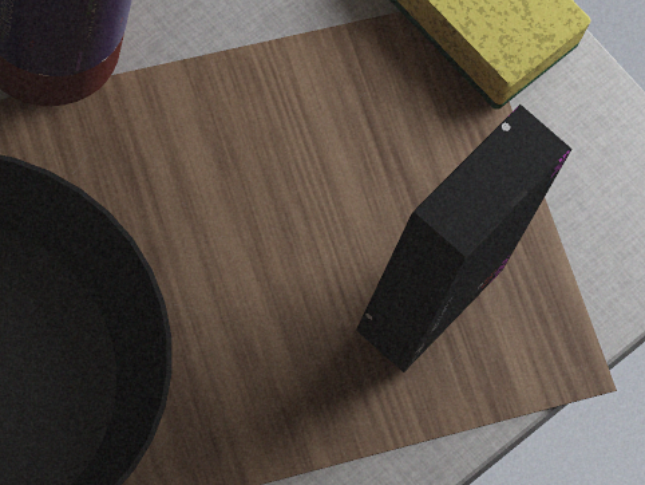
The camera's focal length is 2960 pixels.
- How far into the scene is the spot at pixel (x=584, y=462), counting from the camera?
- ~7.9 ft.
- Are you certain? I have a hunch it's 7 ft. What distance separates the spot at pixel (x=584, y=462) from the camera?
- ~7.9 ft.
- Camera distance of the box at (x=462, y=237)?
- ~5.1 ft.
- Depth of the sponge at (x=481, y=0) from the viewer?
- ~5.9 ft.
